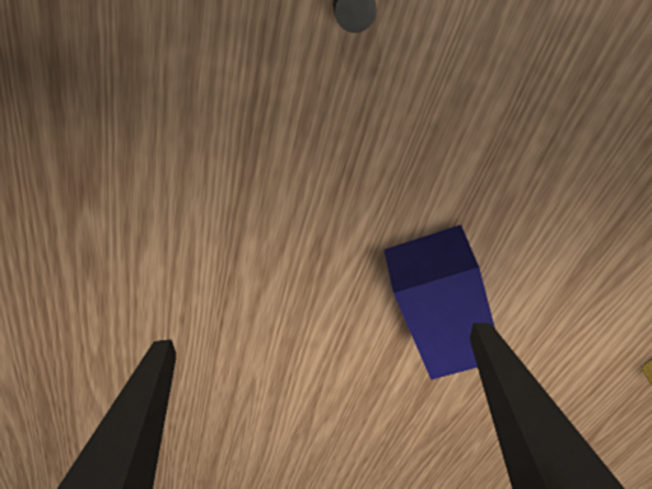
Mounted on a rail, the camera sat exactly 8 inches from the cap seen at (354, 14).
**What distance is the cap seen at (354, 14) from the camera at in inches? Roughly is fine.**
8 inches

